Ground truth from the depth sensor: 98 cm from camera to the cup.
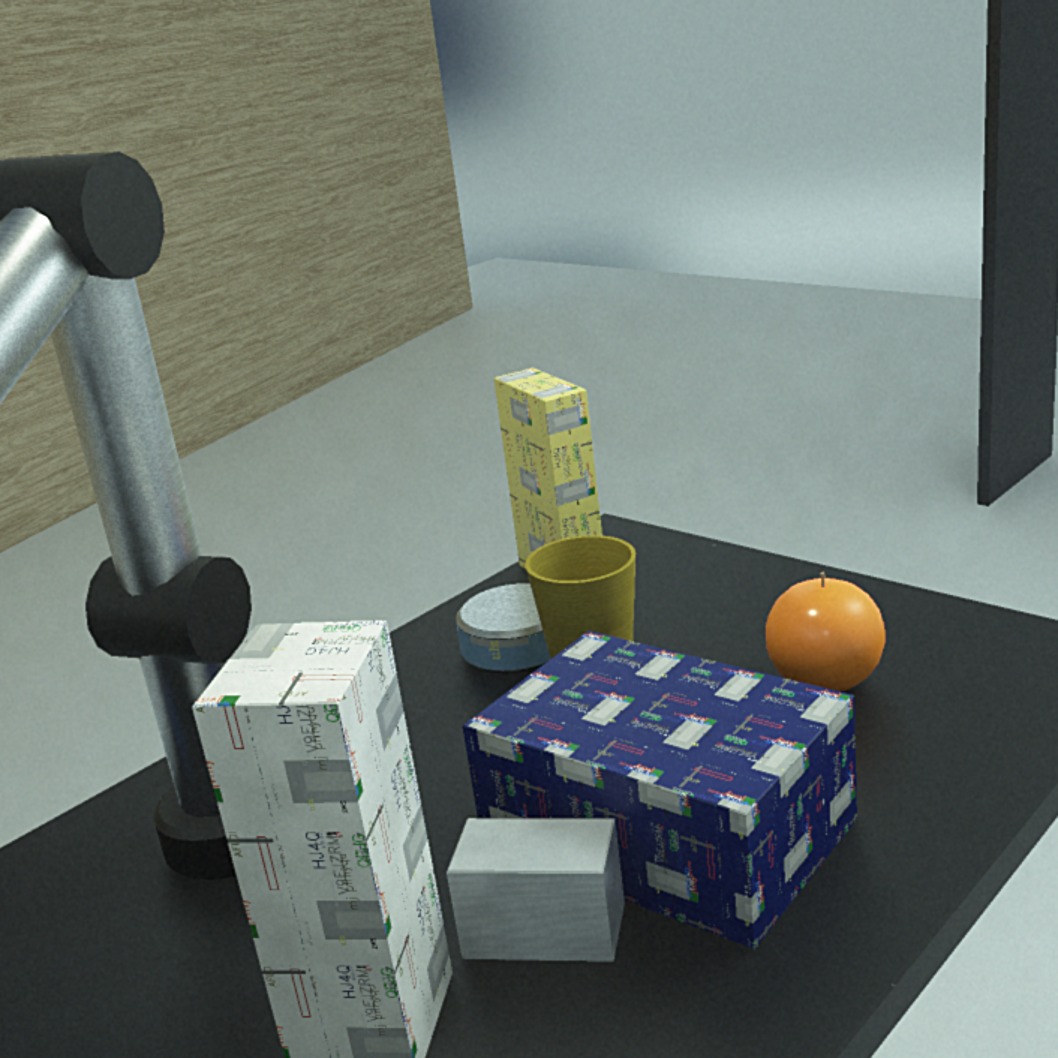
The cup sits 98 cm from the camera.
